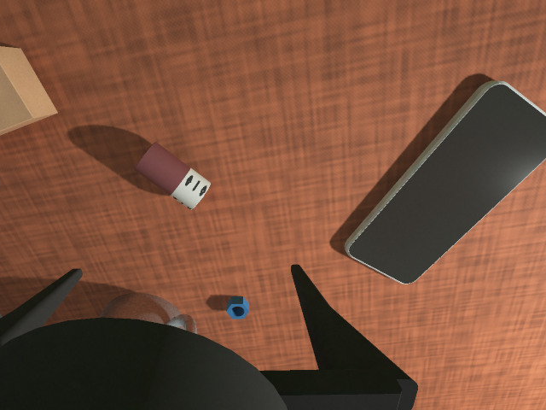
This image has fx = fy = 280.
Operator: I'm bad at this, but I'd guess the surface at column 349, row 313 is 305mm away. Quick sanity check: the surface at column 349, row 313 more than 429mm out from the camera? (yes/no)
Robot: No.
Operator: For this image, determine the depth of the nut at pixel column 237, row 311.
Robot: 278mm.
